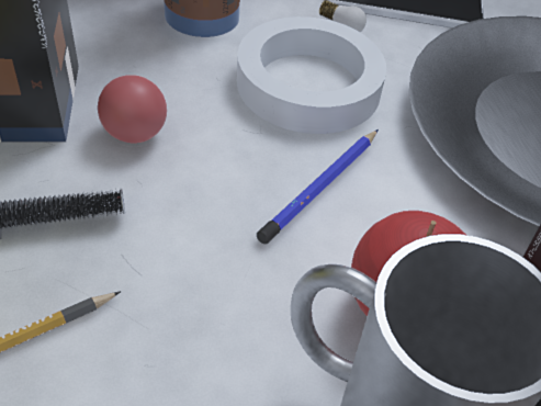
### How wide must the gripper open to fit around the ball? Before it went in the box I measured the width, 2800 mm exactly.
That 2800 mm doesn't fit this picture. I'd estimate 41 mm.

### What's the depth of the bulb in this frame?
548 mm

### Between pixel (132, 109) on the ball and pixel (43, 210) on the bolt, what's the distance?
81 mm

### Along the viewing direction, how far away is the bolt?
379 mm

